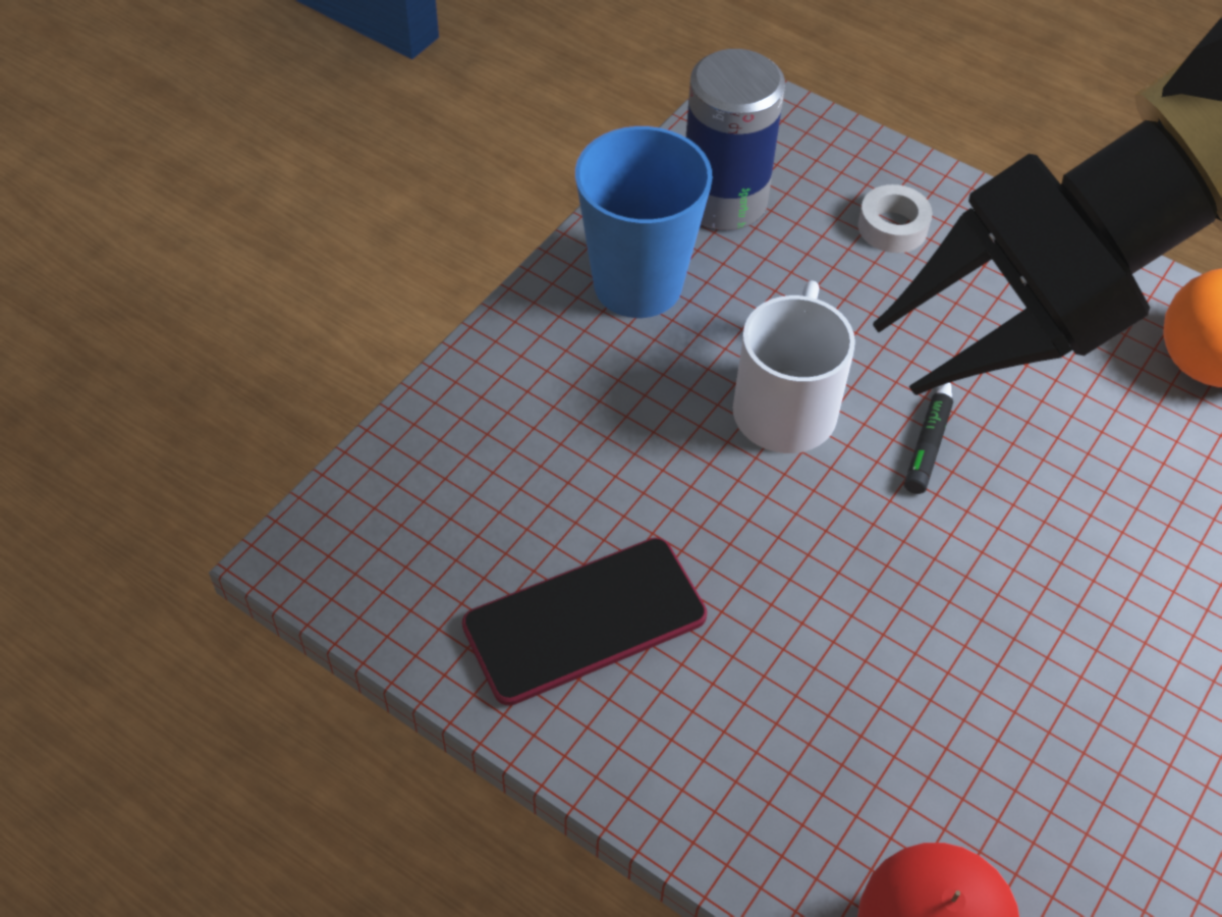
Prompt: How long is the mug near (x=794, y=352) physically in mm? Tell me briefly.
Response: 115 mm or so.

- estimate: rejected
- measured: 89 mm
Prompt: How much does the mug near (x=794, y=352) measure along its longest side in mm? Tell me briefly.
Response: No need to estimate: it's 89 mm.

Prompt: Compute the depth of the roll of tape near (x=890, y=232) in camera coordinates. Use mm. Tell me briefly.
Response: Depth: 847 mm.

